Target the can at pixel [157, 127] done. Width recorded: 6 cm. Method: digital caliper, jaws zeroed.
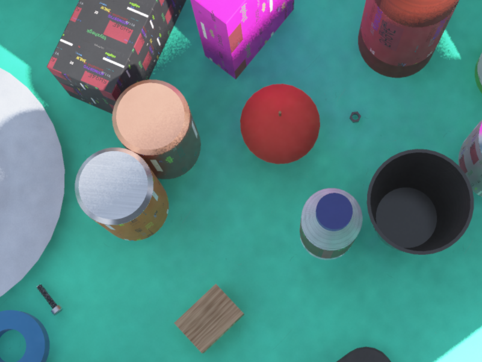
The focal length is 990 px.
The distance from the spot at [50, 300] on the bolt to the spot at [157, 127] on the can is 21 cm.
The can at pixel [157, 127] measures 6 cm across.
